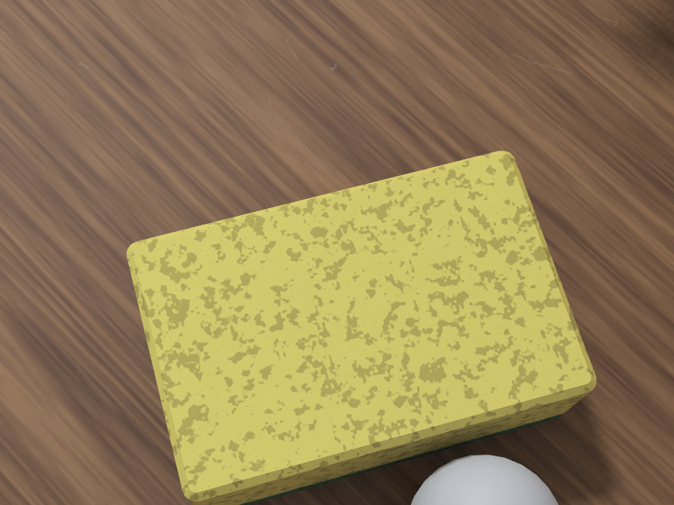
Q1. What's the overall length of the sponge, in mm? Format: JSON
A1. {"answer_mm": 113}

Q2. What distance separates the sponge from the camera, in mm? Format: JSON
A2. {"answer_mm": 271}

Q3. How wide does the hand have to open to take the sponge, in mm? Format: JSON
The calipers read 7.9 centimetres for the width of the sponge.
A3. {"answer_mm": 79}

